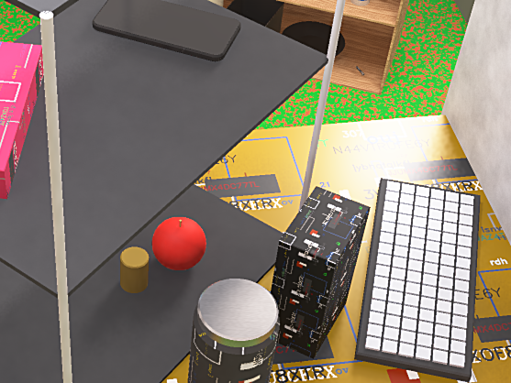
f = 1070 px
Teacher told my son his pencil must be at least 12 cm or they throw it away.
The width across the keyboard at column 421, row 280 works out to 13 cm.
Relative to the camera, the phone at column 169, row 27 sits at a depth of 114 cm.
